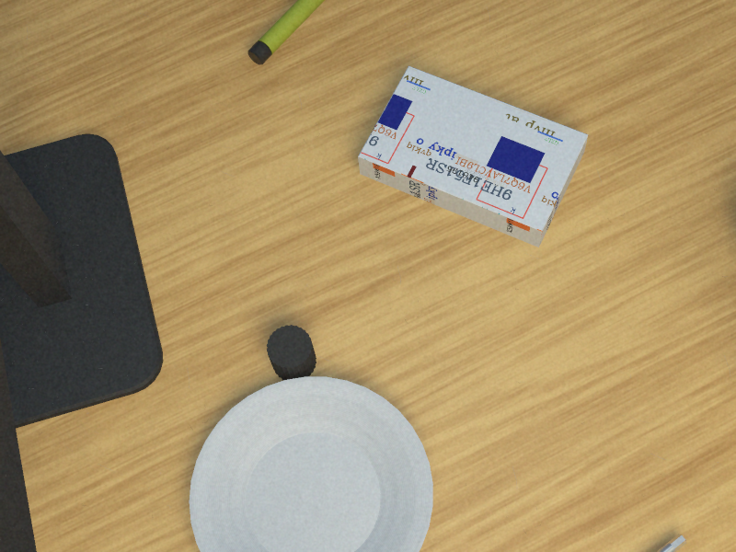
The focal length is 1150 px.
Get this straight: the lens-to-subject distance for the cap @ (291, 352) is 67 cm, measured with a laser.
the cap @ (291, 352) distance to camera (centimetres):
67
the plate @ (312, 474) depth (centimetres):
66.5
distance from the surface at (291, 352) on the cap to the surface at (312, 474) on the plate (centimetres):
7.1
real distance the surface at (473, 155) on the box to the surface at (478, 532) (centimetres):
23.2
